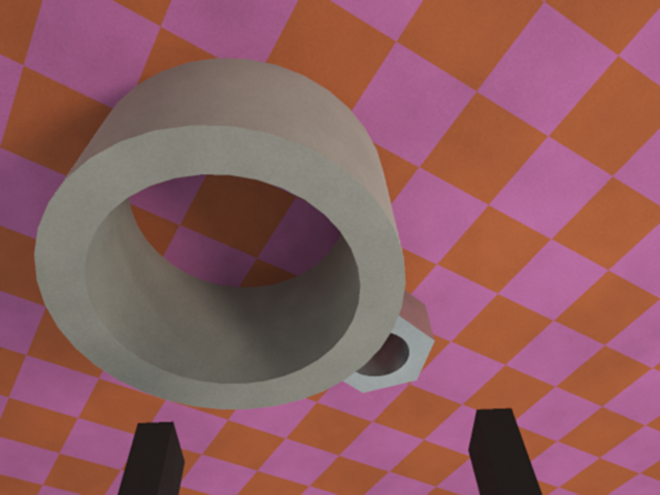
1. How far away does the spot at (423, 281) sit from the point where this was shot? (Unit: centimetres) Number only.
22.4
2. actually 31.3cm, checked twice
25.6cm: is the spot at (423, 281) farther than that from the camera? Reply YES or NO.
YES
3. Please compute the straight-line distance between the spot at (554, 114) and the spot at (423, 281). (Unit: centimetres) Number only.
10.8
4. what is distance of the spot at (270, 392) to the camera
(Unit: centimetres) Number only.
26.1
